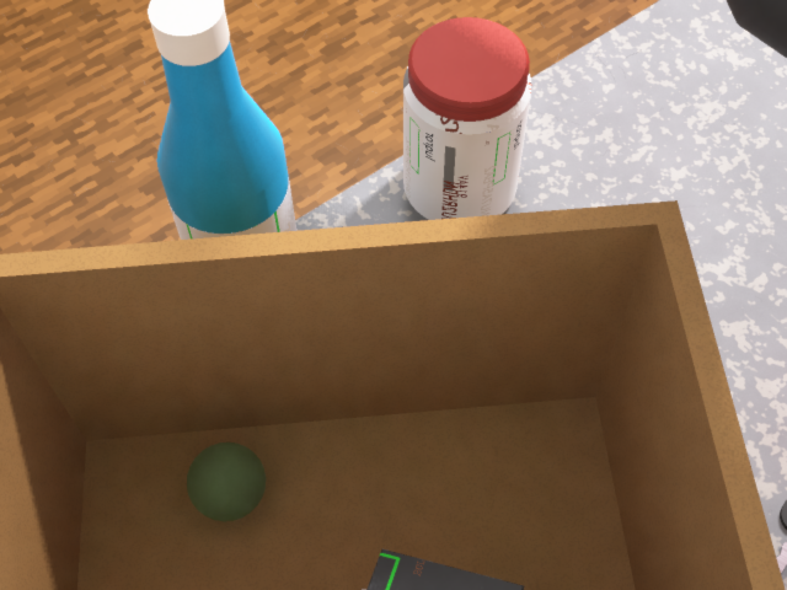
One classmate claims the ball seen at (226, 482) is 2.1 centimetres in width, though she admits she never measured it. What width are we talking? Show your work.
Distance from the camera ≈ 53.4 cm
Edge pixels: (187, 481), (264, 481)
Size in pixels = 264 - 187 = 77 px
Focal length ≈ 1070 px
Real size = distance from the camera · size in pixels / focal length = 53.4 · 77 / 1070 = 3.8 cm
